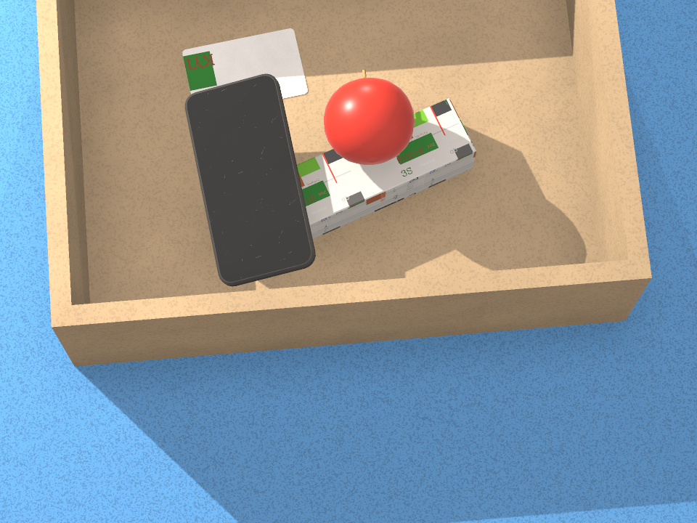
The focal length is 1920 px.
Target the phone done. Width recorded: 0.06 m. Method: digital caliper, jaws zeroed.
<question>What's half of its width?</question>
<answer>0.03 m</answer>
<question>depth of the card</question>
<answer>About 1.23 m</answer>
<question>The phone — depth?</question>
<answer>About 1.16 m</answer>
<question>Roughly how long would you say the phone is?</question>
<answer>About 0.12 m</answer>
